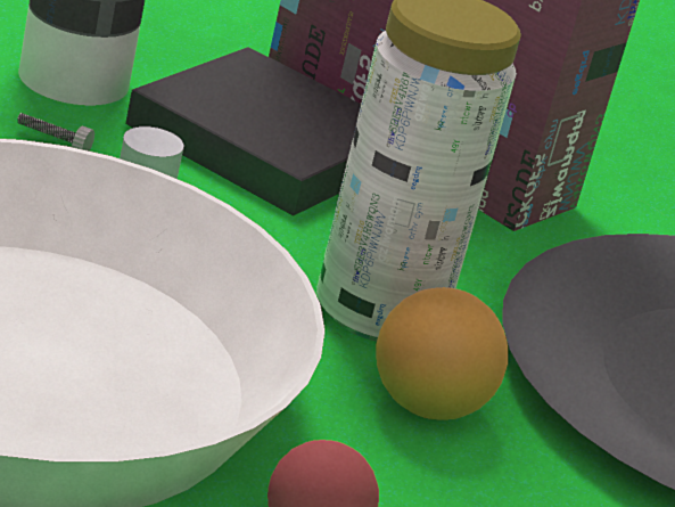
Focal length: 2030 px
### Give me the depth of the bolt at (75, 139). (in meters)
1.011 m

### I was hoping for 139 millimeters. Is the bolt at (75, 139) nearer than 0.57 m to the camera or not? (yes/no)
no

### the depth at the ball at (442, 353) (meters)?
0.847 m

